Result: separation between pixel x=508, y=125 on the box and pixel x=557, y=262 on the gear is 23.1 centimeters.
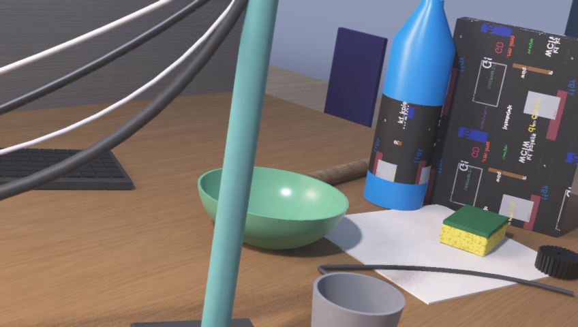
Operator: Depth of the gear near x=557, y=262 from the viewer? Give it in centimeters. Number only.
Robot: 98.8
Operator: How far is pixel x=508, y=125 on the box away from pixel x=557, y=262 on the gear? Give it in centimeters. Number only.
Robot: 23.1
